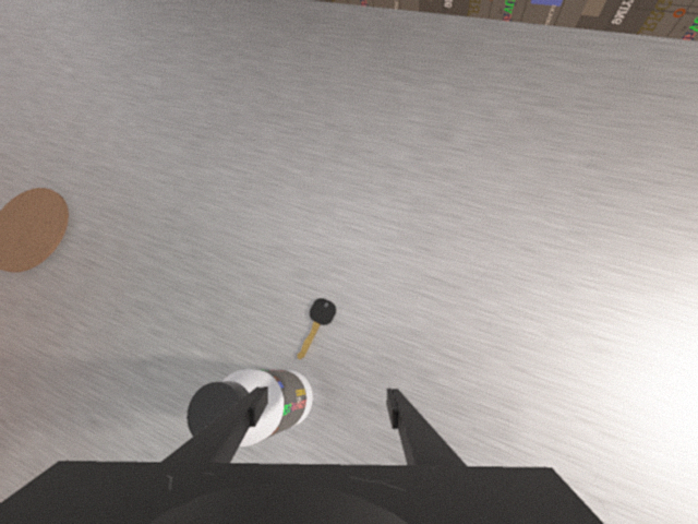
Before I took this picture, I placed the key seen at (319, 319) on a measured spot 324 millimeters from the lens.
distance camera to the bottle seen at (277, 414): 232 millimeters
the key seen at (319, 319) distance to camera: 324 millimeters
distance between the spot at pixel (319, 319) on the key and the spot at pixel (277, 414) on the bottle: 106 millimeters
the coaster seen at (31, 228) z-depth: 420 millimeters
